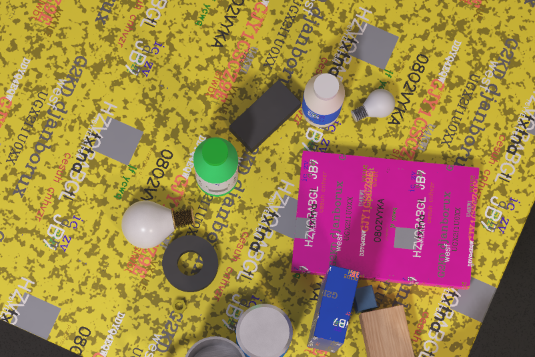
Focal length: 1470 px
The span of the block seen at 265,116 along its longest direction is 0.09 m.
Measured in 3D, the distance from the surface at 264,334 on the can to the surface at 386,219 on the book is 0.24 m.
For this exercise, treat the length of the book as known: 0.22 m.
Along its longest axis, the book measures 0.22 m.
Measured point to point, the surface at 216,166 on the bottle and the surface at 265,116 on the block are 0.15 m apart.
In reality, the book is 0.15 m wide.
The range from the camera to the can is 1.7 m.
